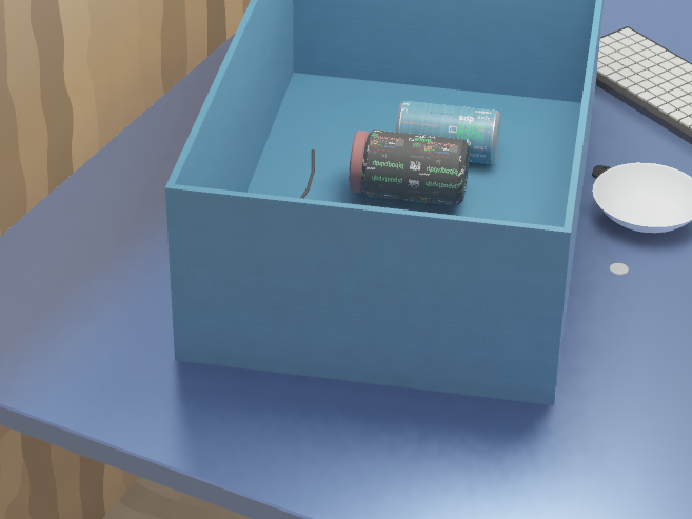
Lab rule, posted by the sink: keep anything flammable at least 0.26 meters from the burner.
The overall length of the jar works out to 0.14 meters.
